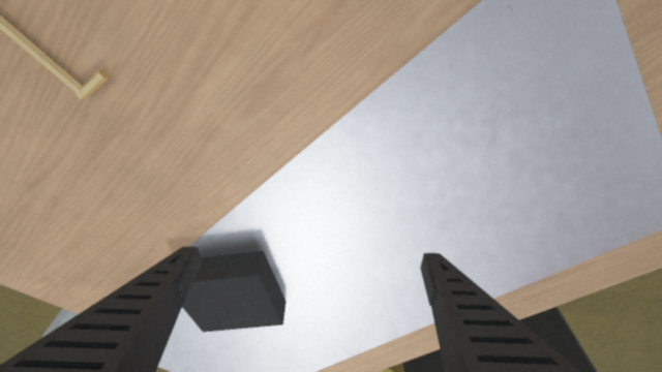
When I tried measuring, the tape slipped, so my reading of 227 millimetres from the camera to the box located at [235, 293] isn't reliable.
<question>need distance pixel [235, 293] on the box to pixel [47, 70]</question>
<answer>201 millimetres.</answer>
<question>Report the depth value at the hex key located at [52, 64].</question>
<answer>177 millimetres.</answer>
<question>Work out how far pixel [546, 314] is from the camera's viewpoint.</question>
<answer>1225 millimetres.</answer>
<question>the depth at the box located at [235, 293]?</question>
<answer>273 millimetres.</answer>
